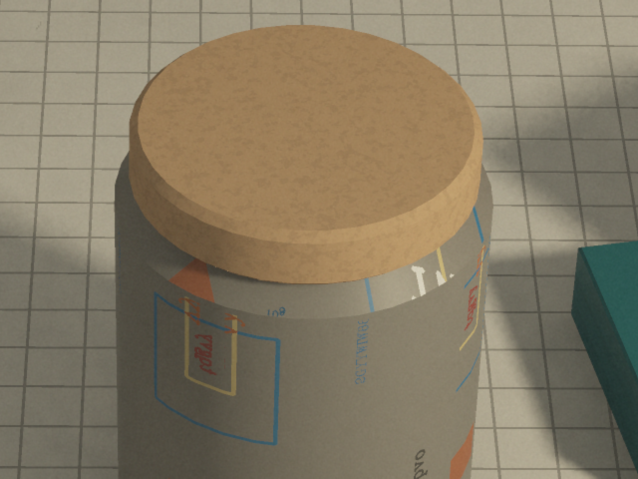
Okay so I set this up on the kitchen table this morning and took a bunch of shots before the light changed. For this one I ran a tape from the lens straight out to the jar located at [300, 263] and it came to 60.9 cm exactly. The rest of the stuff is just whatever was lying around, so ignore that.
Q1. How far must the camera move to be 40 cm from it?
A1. 20.9 cm

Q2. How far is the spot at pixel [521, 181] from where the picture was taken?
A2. 79.3 cm

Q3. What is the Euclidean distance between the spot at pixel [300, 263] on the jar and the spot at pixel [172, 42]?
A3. 23.4 cm

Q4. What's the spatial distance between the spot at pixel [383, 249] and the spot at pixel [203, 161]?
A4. 4 cm

